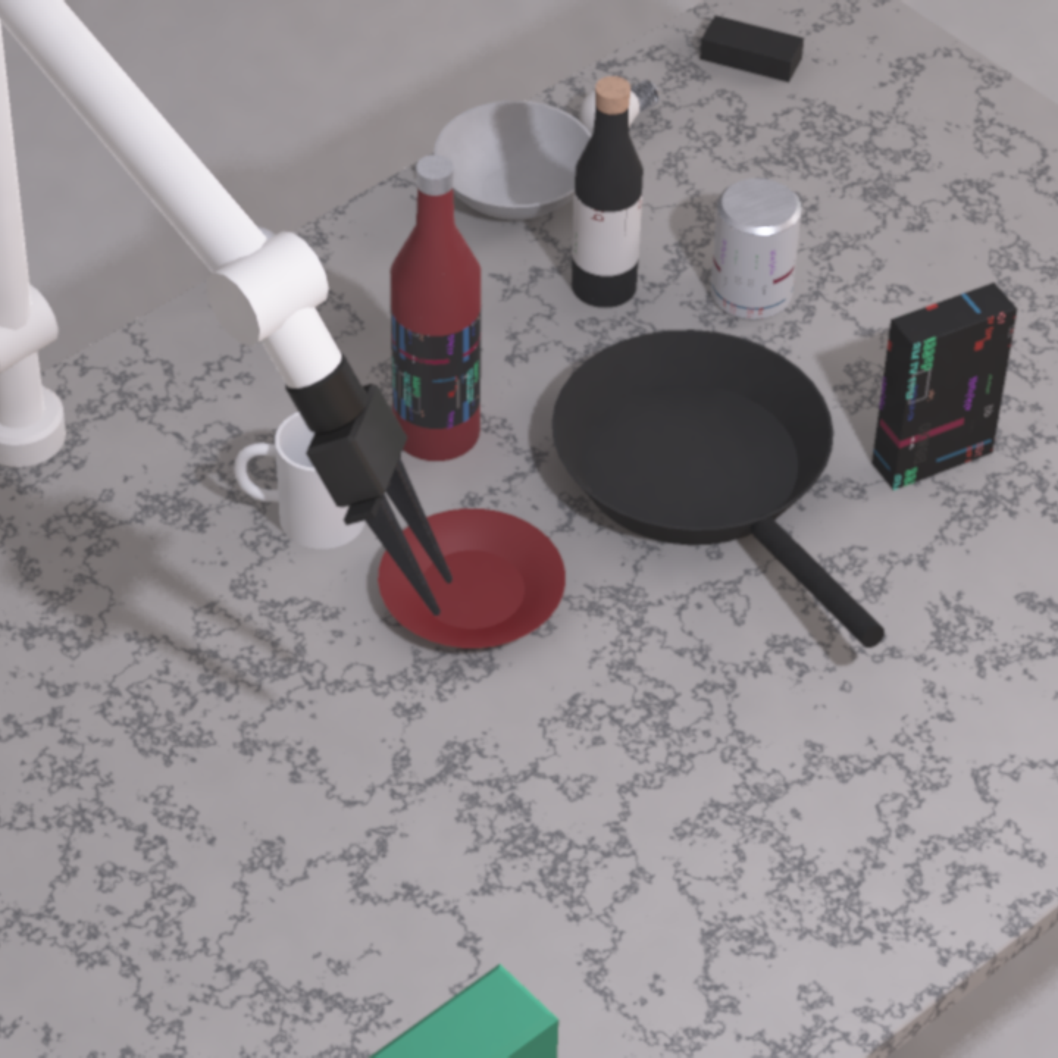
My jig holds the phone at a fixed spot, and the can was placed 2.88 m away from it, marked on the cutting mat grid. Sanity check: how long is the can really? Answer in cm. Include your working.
Depth ≈ 288.0 cm (your figure)
Edge pixels: (750, 318), (761, 178)
Size in pixels = √((761 − 750)² + (318 − 178)²) = 140 px
Focal length ≈ 3270 px
Physical size = depth × size in pixels ÷ focal length = 288.0 × 140 ÷ 3270 = 12.3 cm
